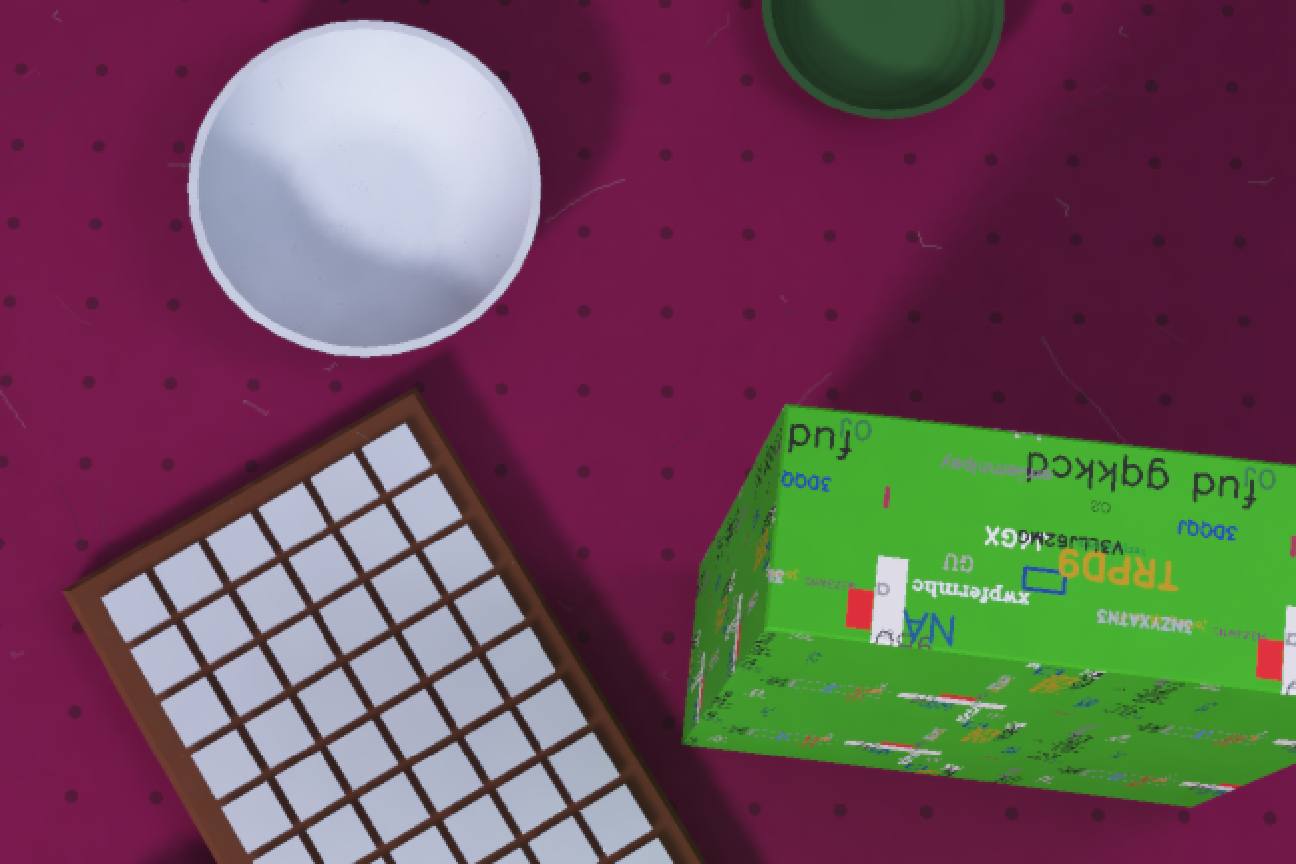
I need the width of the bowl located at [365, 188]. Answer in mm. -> 112
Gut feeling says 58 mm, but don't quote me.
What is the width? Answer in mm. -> 112
